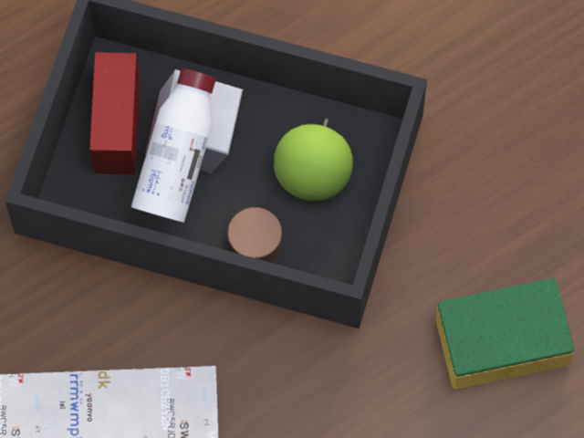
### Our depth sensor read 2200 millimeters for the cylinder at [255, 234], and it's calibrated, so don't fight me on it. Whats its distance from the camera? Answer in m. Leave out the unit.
2.2

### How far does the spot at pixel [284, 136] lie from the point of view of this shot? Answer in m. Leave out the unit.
2.21

